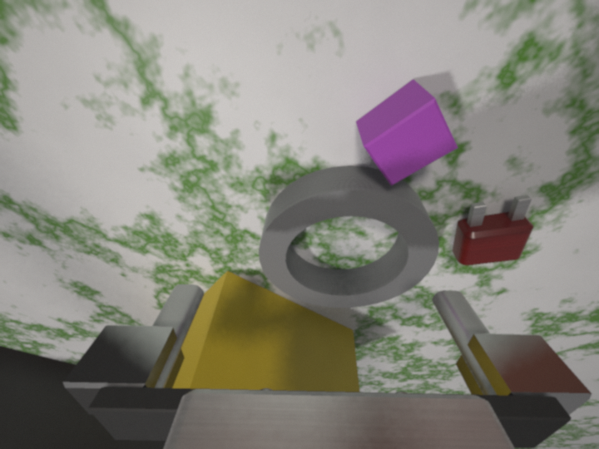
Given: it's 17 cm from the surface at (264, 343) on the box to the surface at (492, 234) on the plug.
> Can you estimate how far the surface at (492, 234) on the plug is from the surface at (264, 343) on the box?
17 cm.
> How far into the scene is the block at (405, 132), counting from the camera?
Around 9.9 cm.
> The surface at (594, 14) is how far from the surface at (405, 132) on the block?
Around 8.2 cm.
